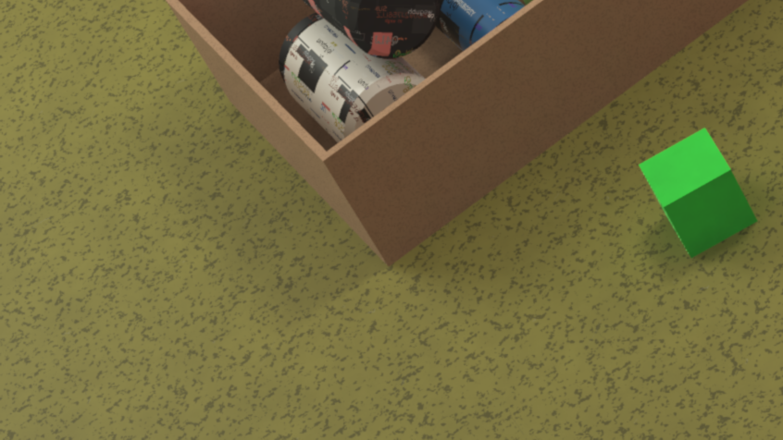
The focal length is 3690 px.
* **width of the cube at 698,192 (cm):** 6
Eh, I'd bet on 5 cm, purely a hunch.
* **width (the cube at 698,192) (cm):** 6
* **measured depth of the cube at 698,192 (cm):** 268
